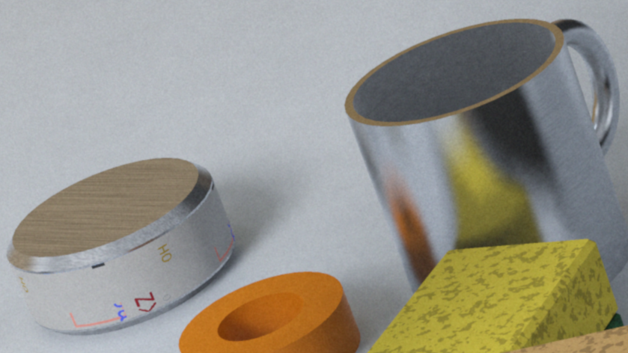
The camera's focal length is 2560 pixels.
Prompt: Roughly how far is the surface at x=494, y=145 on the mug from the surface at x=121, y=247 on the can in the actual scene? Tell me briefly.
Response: Roughly 7.2in.

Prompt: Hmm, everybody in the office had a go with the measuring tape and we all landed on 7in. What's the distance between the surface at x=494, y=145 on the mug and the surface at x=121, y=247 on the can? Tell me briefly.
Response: Straight line: 7in.

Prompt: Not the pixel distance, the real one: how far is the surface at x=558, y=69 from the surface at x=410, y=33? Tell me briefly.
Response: I get 12.1in.

